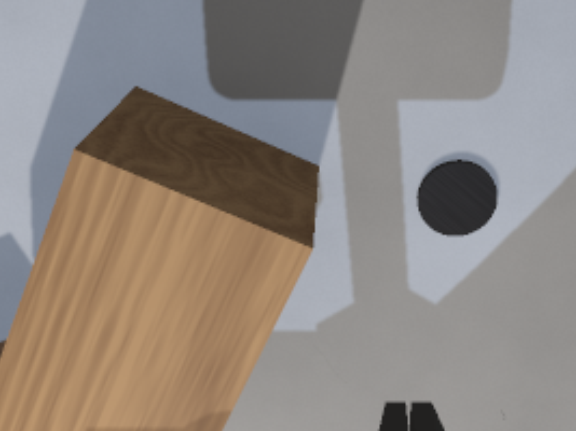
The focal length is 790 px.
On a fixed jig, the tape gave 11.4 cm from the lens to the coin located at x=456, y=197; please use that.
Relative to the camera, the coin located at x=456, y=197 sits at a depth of 11.4 cm.
